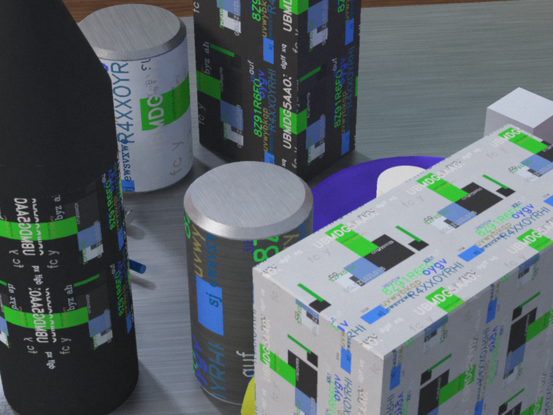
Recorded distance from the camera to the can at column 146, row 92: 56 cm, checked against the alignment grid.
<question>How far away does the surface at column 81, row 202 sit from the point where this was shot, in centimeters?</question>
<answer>41.5 cm</answer>
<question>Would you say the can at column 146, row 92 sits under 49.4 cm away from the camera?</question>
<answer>no</answer>
